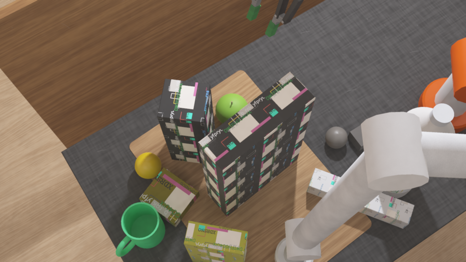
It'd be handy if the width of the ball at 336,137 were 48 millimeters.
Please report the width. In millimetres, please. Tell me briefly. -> Somewhere near 41 millimeters.
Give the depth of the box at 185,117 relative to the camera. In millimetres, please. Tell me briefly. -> Around 920 millimeters.
